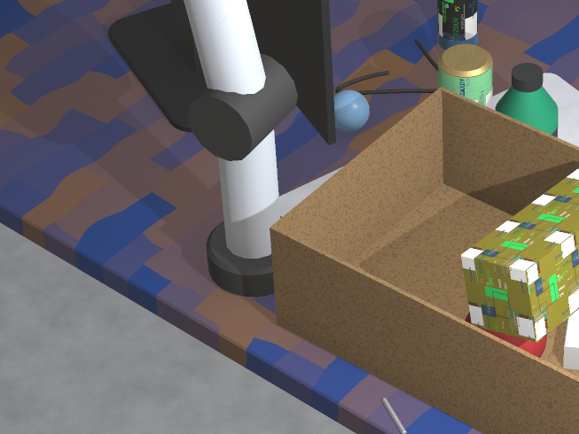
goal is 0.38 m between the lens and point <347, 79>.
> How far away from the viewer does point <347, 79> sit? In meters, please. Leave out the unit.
2.47
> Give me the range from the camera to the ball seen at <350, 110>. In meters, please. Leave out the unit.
2.37
